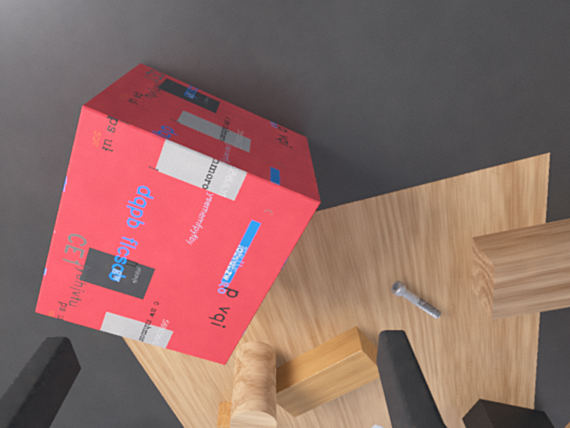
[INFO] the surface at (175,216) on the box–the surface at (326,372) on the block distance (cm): 23.8
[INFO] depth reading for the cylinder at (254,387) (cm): 35.1
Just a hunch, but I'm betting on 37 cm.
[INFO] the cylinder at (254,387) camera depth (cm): 35.1
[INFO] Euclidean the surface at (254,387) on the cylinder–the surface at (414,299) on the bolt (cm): 15.8
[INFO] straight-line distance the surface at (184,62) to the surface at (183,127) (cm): 7.7
